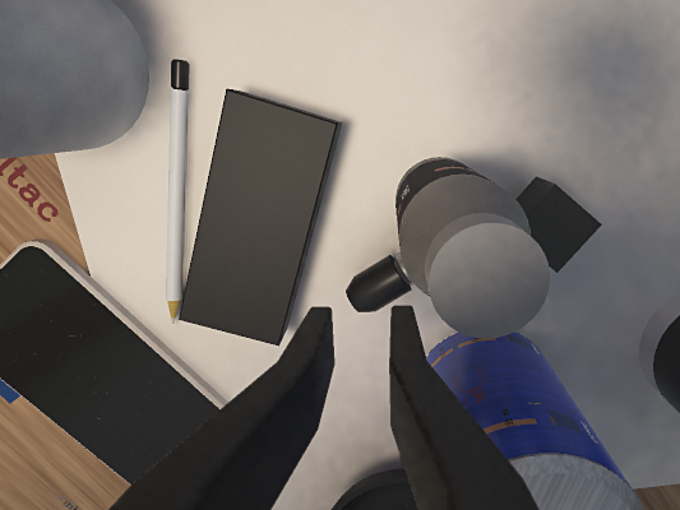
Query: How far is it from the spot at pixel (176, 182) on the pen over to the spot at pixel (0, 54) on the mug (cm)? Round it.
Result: 10
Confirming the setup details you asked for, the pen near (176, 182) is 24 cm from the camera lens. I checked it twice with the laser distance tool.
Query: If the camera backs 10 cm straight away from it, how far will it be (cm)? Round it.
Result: 34
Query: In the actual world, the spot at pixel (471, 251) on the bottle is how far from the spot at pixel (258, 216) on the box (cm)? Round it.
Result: 13
